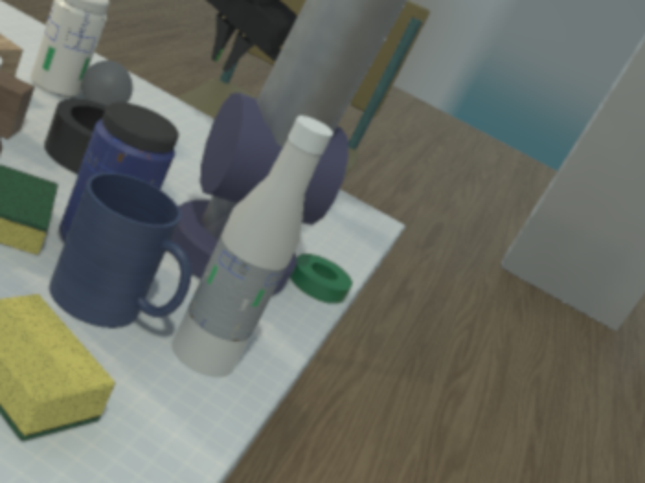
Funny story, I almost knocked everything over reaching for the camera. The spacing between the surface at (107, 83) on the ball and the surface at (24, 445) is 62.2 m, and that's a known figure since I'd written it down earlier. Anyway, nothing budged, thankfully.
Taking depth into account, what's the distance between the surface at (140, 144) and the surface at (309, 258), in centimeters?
28.8 centimeters
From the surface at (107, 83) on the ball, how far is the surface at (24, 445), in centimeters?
That 62.2 m doesn't fit this picture. I'd estimate 62.2 centimeters.
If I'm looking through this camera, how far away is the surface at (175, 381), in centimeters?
74.9 centimeters
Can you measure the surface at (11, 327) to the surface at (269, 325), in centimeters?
30.4 centimeters
